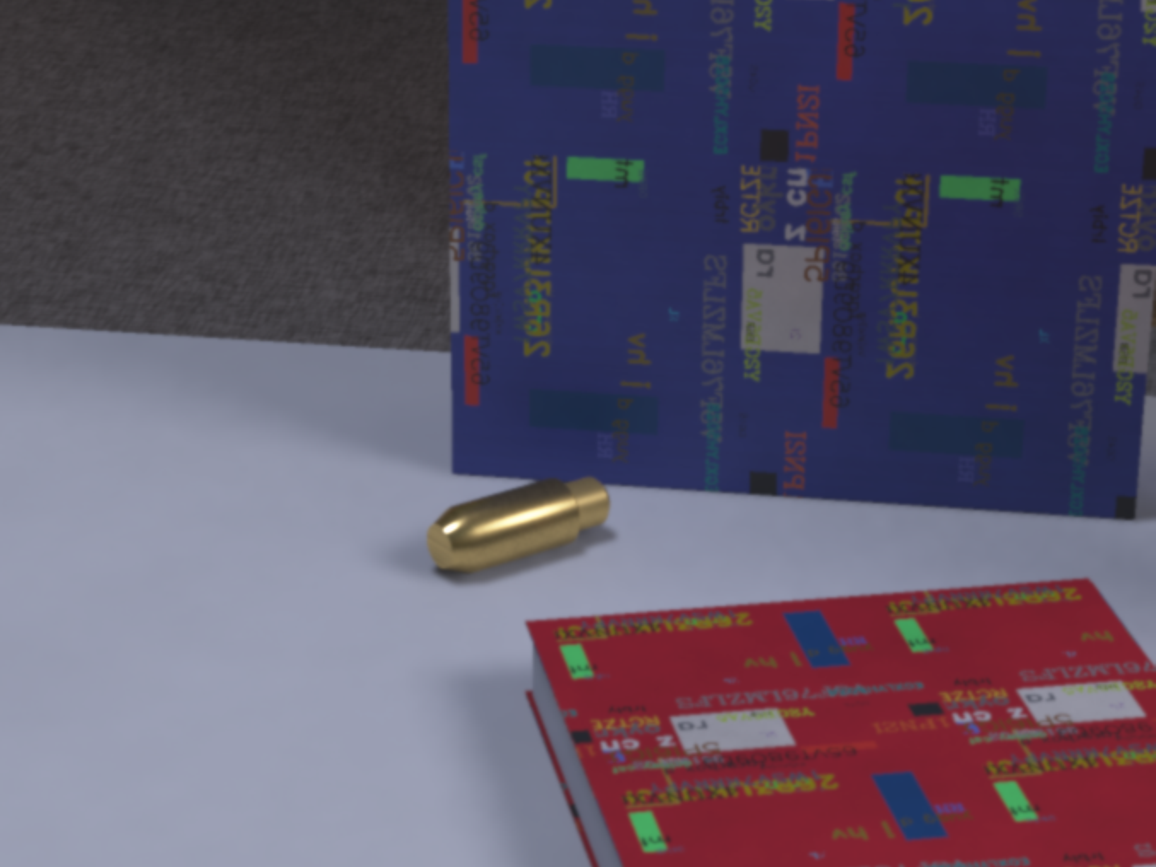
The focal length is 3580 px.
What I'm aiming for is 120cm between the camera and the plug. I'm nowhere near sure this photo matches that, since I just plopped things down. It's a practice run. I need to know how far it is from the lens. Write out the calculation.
Physical size ≈ 1.8 cm
Edges: (509, 491), (527, 555)
Size in the image = sqrt((527 - 509)^2 + (555 - 491)^2) = 66 px
Distance = focal length * physical size / size in the image = 3580 * 1.8 / 66 = 97.6 cm
